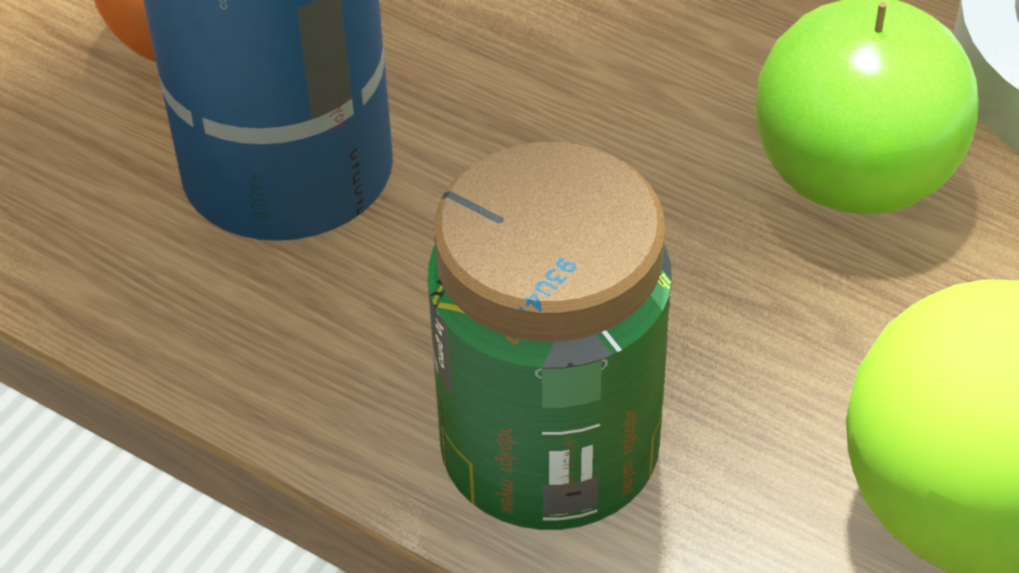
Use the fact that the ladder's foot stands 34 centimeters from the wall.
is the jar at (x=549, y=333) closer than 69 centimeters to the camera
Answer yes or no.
Yes.
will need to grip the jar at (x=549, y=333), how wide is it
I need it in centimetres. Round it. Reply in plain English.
The jar at (x=549, y=333): about 6 centimeters.
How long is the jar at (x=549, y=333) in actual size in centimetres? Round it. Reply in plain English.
My estimate is 11 centimeters.
